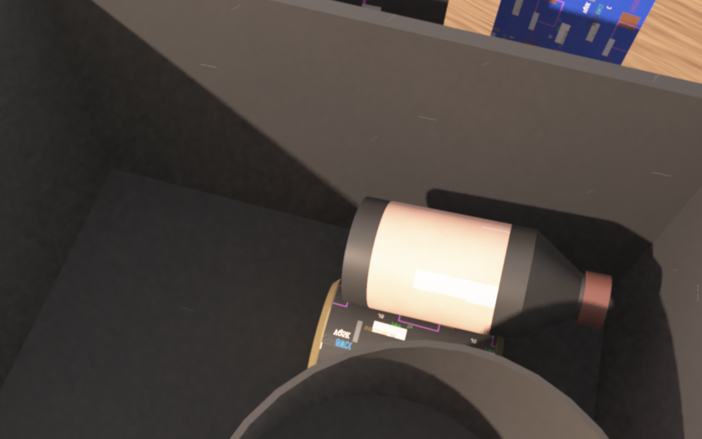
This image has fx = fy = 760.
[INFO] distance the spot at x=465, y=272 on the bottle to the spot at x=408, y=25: 0.13 meters
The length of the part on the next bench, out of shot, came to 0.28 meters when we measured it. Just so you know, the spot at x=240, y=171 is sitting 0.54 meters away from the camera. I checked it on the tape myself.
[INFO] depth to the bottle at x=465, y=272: 0.41 meters
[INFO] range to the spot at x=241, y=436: 0.31 meters
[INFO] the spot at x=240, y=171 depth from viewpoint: 0.54 meters
